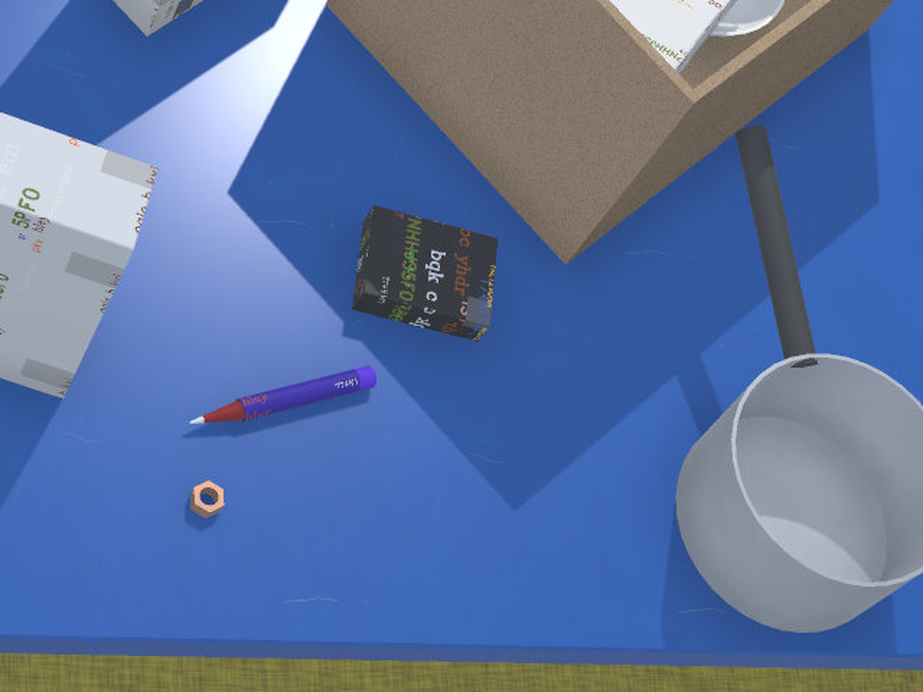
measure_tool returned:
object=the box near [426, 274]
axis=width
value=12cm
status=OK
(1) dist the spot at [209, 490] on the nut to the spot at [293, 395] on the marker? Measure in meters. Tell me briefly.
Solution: It comes to 0.11m.
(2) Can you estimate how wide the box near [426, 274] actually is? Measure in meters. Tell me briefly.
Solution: From what you told me, 0.12m.
